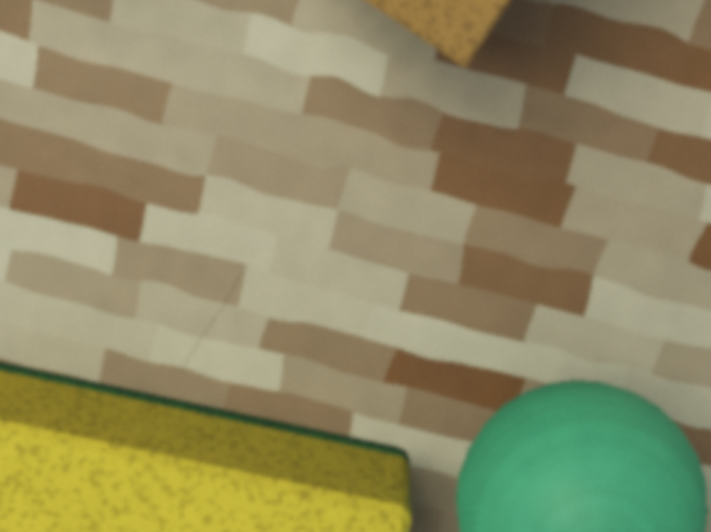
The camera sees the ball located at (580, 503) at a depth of 25.4 centimeters.
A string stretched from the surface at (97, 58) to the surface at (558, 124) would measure 10.9 centimeters.
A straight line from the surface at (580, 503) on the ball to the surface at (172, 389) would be 11 centimeters long.
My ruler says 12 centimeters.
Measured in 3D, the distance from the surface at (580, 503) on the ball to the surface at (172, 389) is 12 centimeters.
